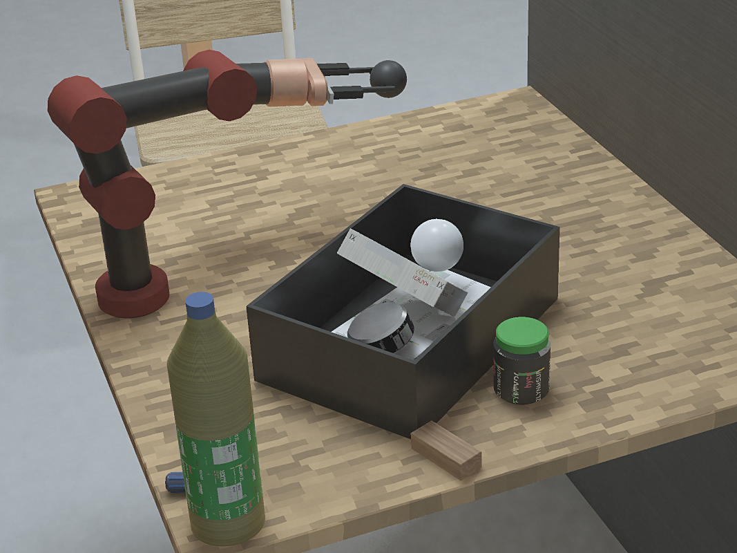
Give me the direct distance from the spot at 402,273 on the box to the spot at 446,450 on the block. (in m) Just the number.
0.27
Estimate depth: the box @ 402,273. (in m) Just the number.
1.9
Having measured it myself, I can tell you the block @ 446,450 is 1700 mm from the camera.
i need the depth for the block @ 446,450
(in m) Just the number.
1.7
